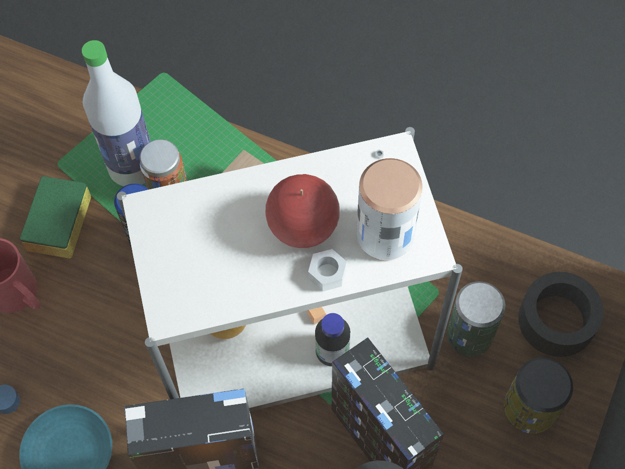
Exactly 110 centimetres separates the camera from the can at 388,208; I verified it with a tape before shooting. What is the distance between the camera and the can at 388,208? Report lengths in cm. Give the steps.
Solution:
Distance from the camera ~ 110.0 cm (from the question)
There's nothing to calculate: the depth is 110.0 cm.
